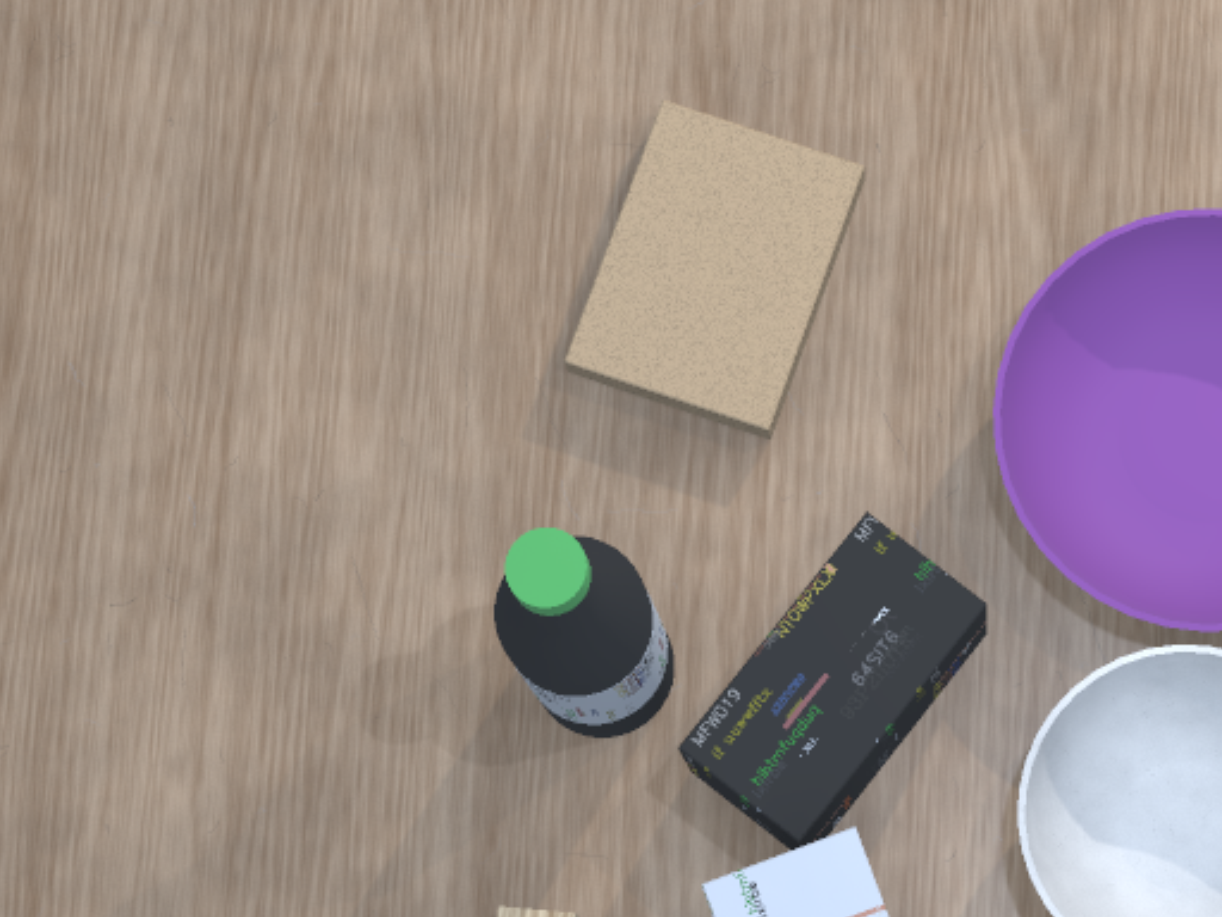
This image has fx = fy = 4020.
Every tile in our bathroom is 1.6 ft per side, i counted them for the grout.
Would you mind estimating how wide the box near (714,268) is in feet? 0.3
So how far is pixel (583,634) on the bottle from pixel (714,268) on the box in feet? 0.8
